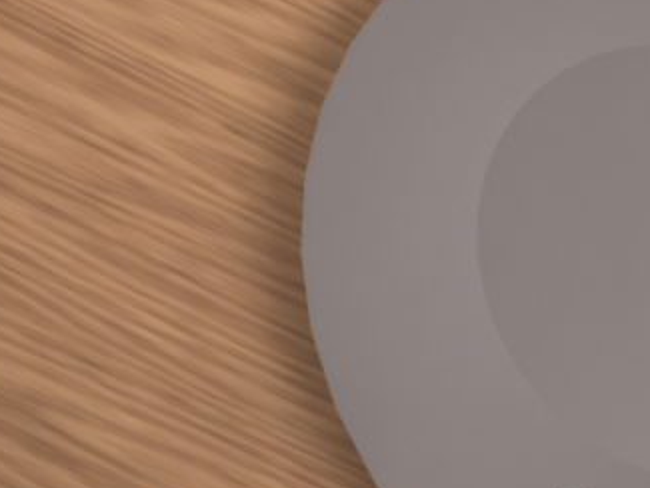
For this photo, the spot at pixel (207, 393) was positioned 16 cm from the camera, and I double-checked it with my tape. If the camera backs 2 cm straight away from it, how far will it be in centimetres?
18 cm
